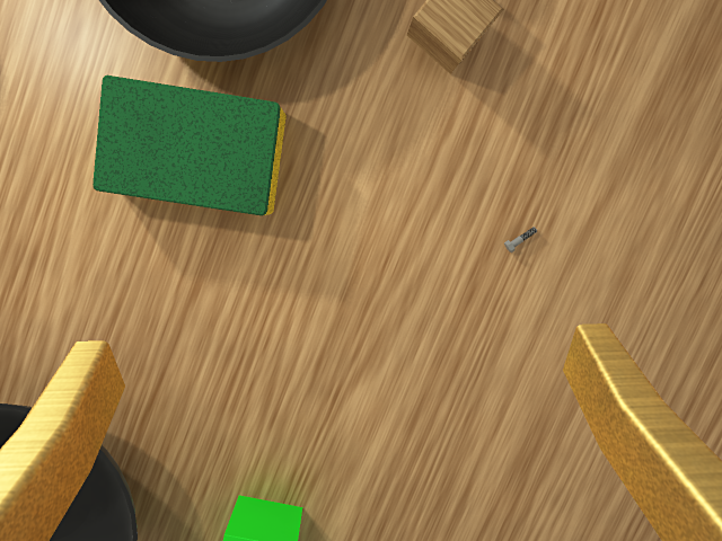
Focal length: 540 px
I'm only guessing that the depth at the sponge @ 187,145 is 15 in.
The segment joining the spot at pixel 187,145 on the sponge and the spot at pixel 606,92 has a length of 11.1 in.
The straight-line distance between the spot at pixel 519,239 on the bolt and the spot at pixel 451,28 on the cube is 5.7 in.
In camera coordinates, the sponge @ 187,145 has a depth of 13.1 in.
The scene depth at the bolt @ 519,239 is 14.8 in.
